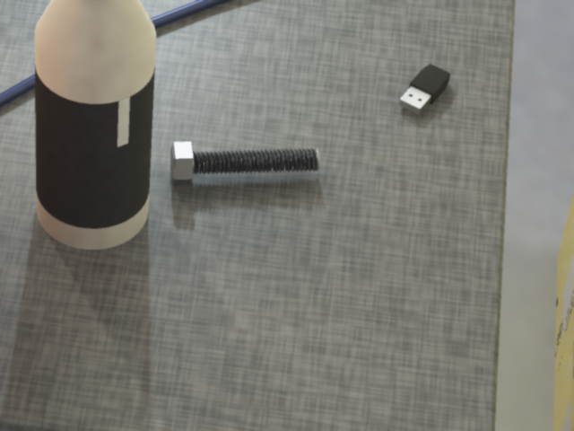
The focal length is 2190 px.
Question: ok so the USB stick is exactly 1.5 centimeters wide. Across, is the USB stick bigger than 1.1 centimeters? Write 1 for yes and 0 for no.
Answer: 1

